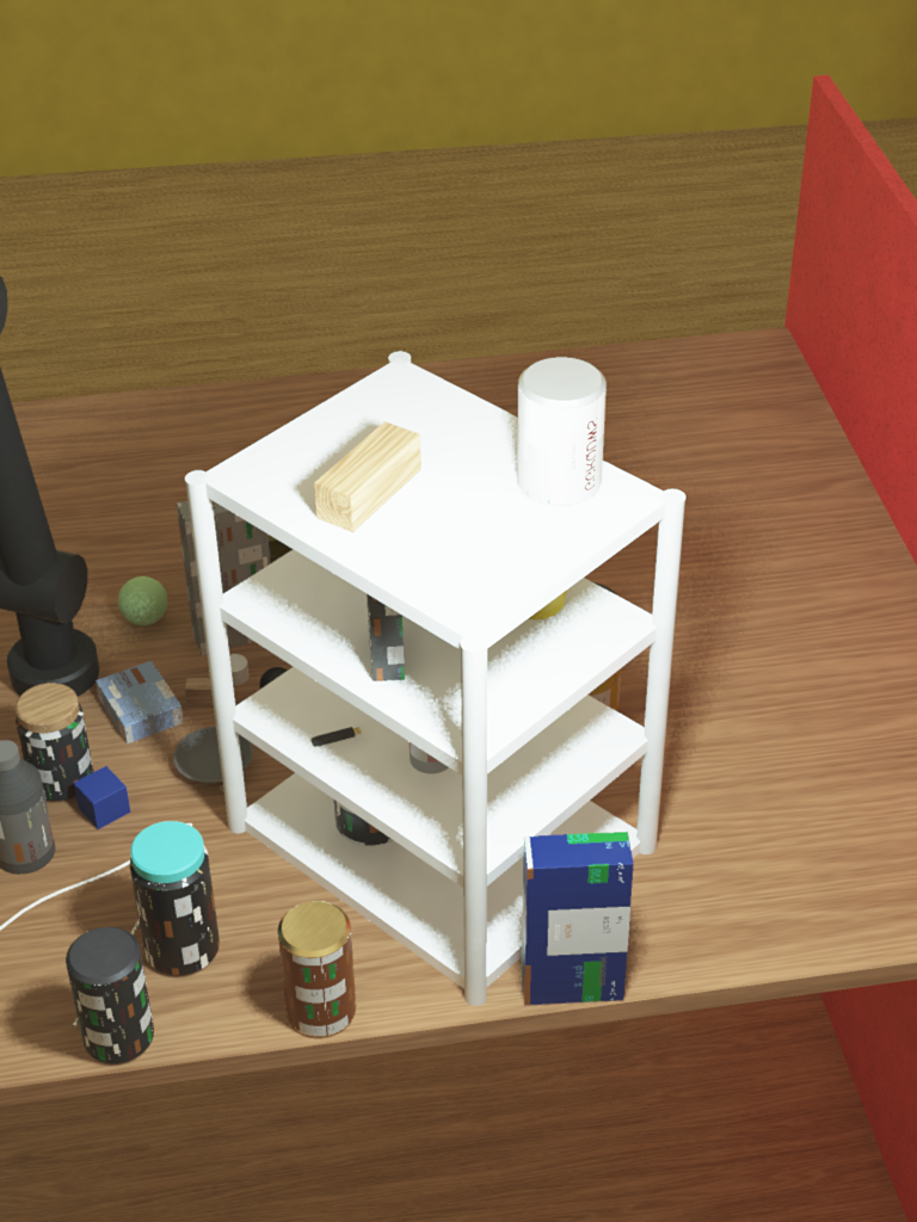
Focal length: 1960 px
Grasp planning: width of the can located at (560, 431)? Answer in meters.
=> 0.07 metres
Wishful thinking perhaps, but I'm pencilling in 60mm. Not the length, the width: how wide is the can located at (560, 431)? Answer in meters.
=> 0.07 metres
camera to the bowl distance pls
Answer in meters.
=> 2.1 metres
